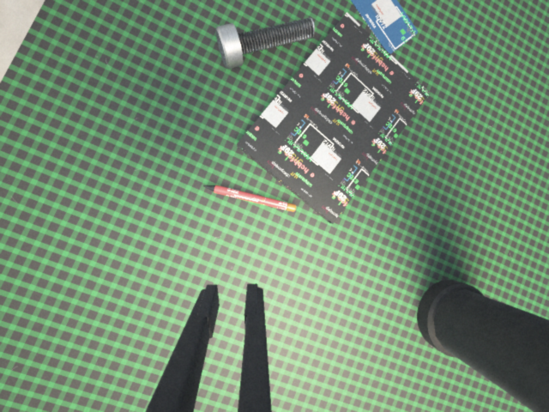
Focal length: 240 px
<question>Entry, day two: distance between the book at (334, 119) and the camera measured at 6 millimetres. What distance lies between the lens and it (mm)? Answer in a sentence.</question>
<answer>That 6 millimetres doesn't fit this picture. I'd estimate 278 millimetres.</answer>
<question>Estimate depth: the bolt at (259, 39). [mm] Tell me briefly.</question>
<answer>Roughly 251 millimetres.</answer>
